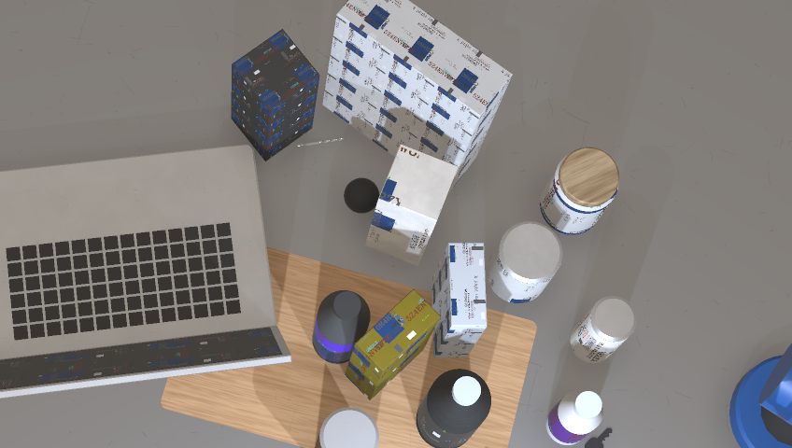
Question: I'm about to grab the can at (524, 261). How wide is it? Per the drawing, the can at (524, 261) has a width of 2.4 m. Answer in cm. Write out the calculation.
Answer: 2.4 m can't be right, so I'll go by the picture.
Depth ~ 210.1 cm
Endpoints: (497, 246), (551, 278)
Size in pixels = sqrt((551 - 497)**2 + (278 - 246)**2) = 63 px
Focal length ~ 1830 px
Actual size = depth * size in pixels / focal length = 210.1 * 63 / 1830 = 7.2 cm
